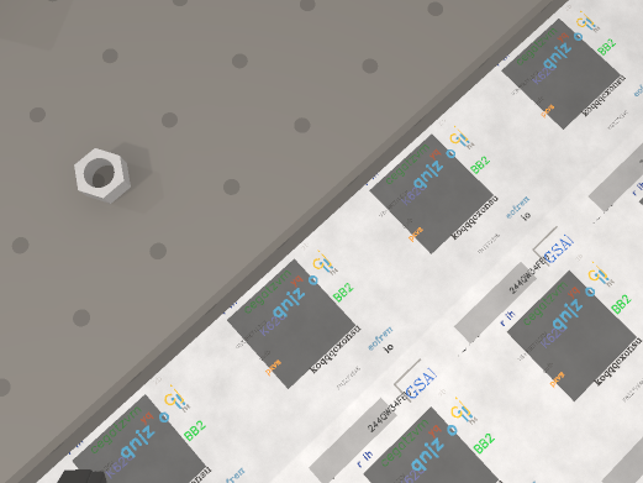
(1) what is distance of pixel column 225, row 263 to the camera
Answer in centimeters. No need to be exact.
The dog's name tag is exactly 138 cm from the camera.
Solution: 16 cm
